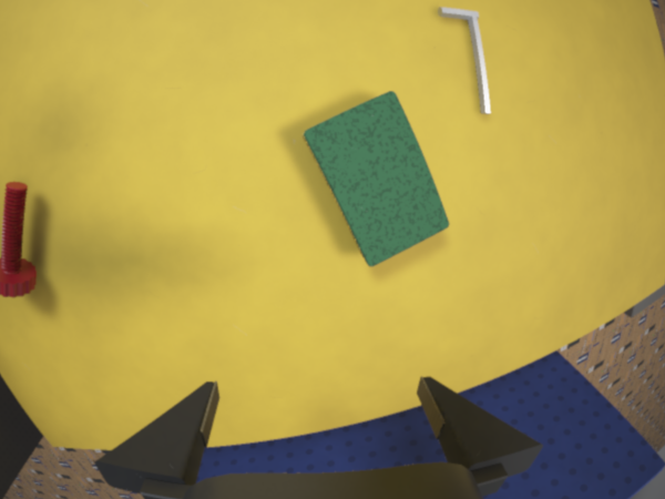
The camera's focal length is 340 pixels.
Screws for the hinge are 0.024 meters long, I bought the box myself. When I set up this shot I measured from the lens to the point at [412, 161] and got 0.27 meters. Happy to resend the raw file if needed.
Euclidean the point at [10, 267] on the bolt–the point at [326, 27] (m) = 0.404
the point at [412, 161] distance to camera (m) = 0.27
